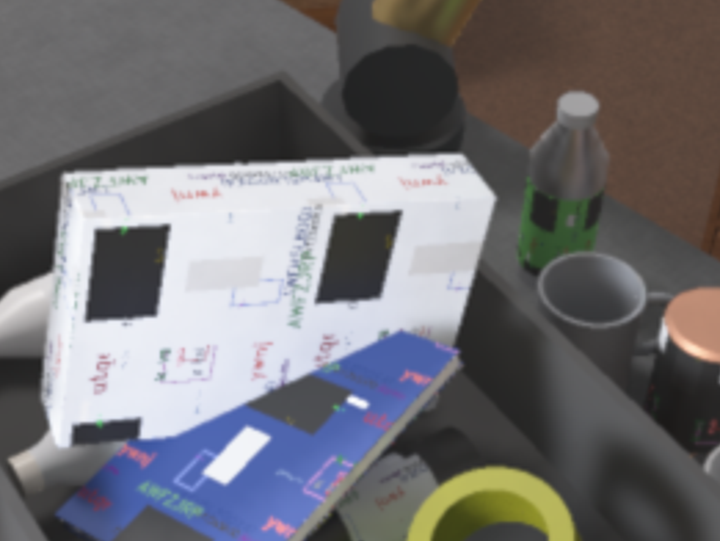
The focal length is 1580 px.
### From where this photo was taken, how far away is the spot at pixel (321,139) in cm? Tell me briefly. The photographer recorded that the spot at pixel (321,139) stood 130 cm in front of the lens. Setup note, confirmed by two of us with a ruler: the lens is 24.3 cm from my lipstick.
Depth: 130 centimeters.

